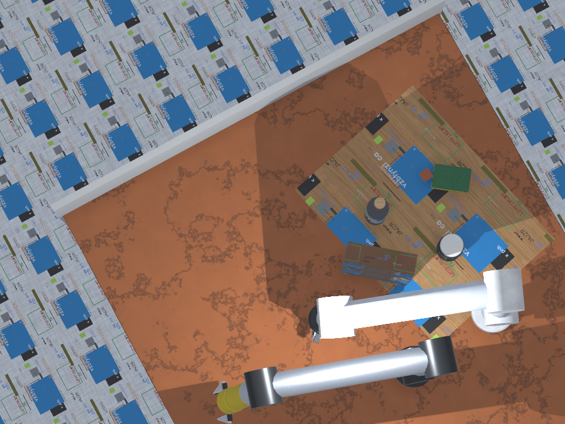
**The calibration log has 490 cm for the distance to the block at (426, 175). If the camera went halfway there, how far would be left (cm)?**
245

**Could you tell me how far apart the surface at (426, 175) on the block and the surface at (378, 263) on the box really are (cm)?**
41

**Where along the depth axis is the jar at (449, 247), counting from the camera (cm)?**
479

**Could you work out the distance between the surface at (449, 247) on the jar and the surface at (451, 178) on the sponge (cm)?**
21

